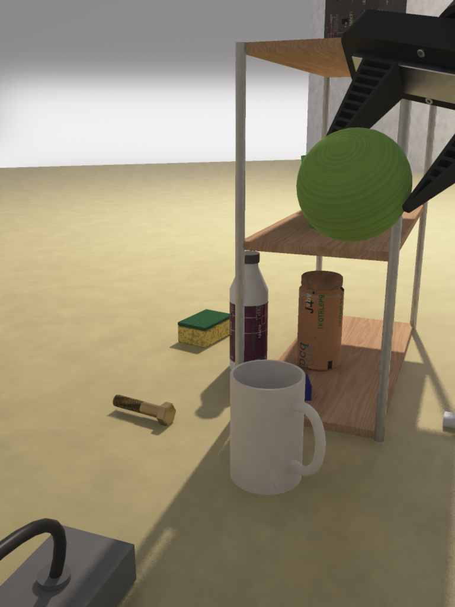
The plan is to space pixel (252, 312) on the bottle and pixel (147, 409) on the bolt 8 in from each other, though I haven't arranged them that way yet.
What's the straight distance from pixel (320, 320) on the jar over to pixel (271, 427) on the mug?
11.4 in

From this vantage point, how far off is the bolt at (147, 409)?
29.1 in

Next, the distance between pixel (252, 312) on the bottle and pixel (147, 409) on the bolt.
8.3 in

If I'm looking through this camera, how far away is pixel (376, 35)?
14.1 in

